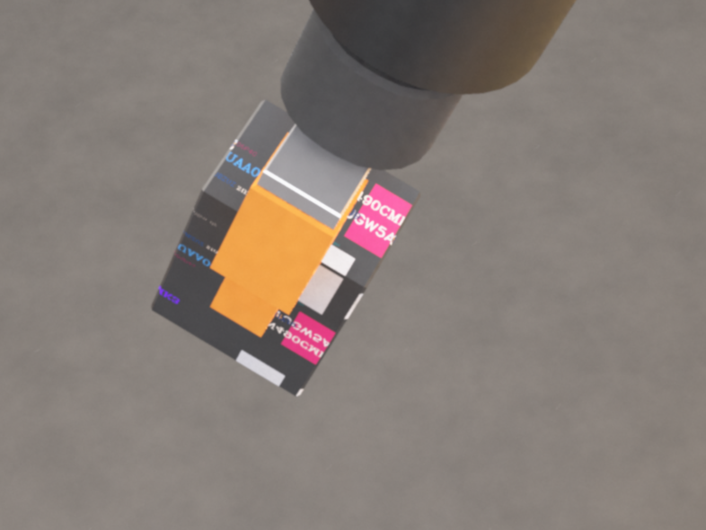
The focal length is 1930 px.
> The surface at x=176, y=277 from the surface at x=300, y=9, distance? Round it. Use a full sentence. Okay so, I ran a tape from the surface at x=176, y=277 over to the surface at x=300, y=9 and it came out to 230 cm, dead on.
Between the surface at x=176, y=277 and the surface at x=300, y=9, the distance is 230 cm.
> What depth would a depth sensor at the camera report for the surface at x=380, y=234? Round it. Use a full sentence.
Seen from the camera, the surface at x=380, y=234 lies at a depth of 73 cm.
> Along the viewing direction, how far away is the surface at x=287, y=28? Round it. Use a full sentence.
Along the camera's viewing axis, the surface at x=287, y=28 is 300 cm out.
